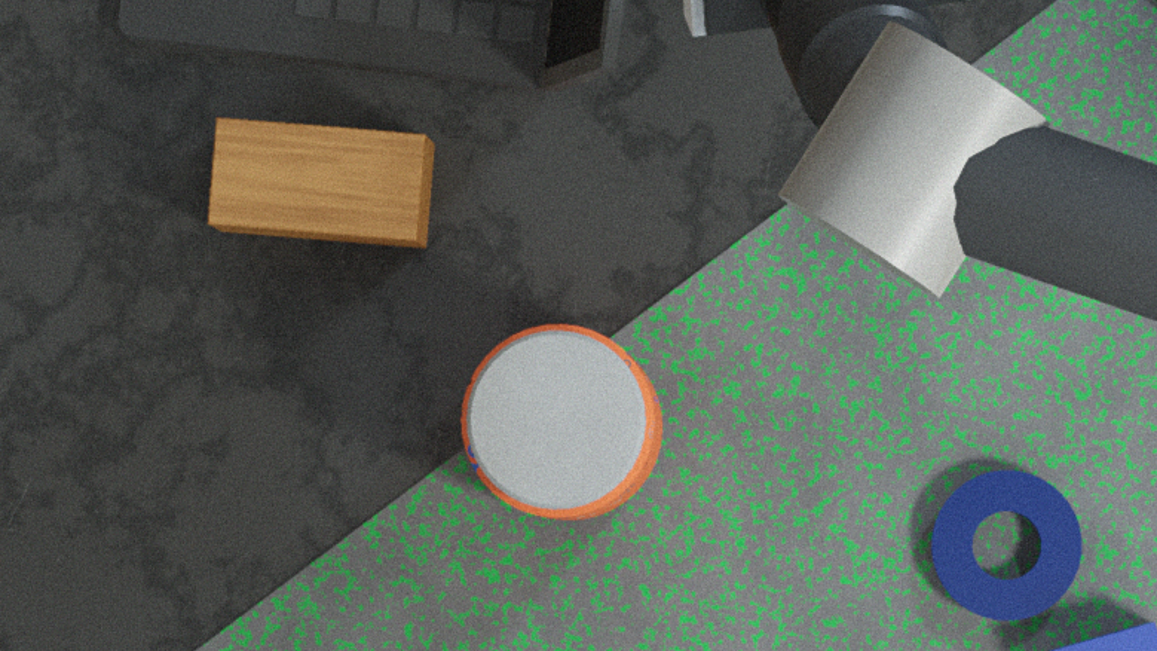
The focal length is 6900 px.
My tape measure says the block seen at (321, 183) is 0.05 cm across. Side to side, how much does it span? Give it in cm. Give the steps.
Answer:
0.05 cm can't be right, so I'll go by the picture.
Depth ≈ 315.0 cm
Endpoints: (316, 237), (325, 126)
Size in the image = sqrt((325 - 316)^2 + (237 - 126)^2) = 111 px
Real size = depth * size in the image / focal length = 315.0 * 111 / 6900 = 5.1 cm
